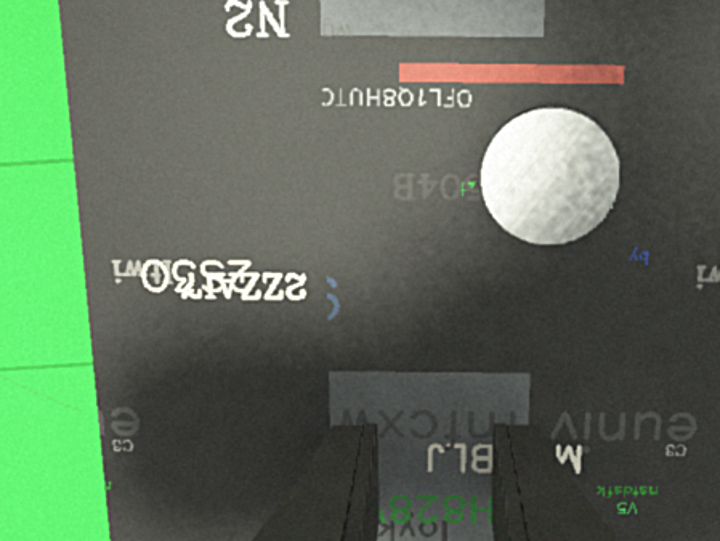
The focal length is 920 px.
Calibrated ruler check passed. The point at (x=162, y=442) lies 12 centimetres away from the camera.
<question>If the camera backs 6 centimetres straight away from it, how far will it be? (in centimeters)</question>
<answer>18</answer>
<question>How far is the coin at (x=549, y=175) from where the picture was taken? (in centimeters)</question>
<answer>10.4</answer>
